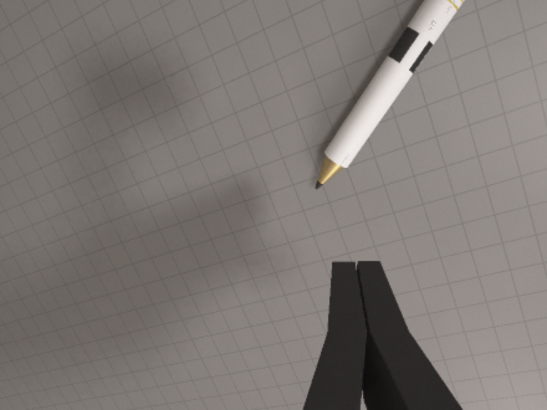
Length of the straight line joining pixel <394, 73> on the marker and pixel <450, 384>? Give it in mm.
About 181mm.

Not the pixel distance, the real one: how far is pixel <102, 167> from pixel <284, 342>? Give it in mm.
About 159mm.

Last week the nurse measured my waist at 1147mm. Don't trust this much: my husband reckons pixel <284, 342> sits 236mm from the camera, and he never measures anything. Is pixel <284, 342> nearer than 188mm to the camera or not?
Nope.

